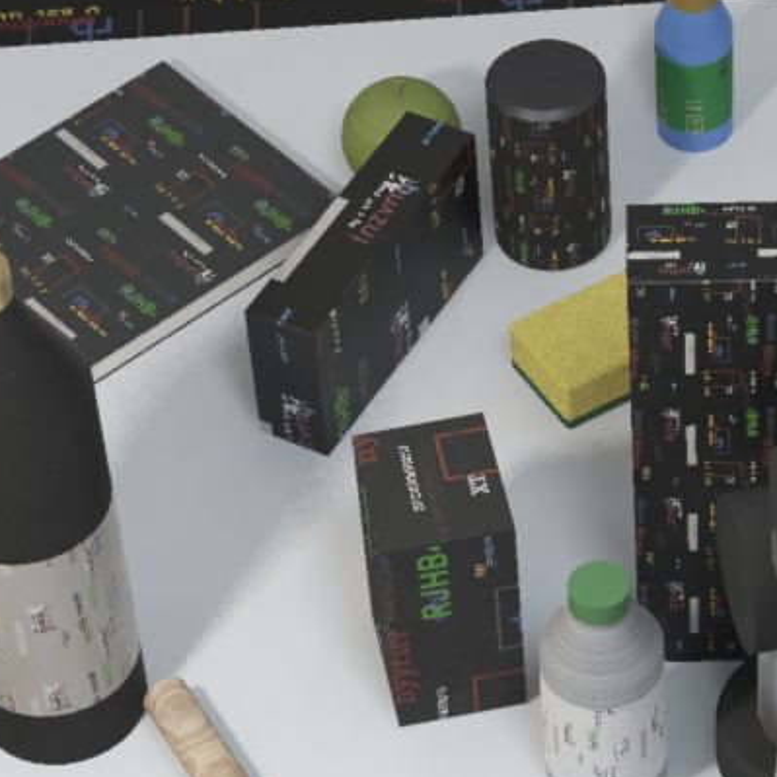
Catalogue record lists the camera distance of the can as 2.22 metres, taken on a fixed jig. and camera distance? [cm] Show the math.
Depth ≈ 222.0 cm, as given
No estimate is needed, so the answer is 222.0 cm.
